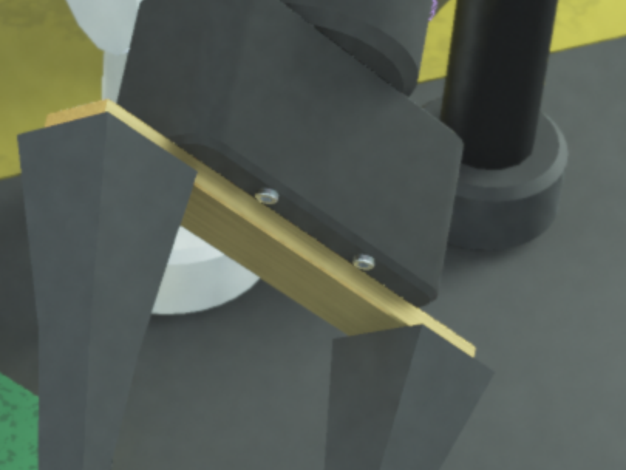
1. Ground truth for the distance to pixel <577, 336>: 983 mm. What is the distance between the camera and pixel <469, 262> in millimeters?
1006 mm
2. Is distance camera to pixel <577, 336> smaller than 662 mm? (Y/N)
N
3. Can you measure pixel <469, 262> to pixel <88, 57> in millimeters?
172 mm
